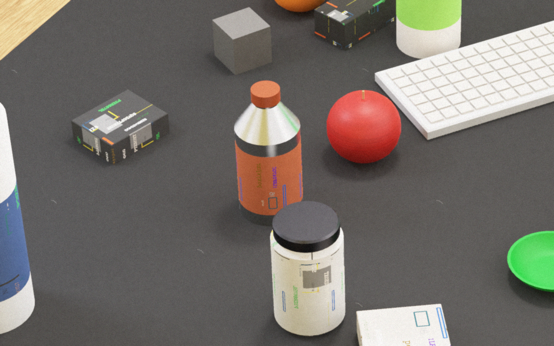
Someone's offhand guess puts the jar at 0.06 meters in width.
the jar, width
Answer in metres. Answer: 0.07 meters
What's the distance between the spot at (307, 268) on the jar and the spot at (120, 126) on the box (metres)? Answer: 0.39 meters
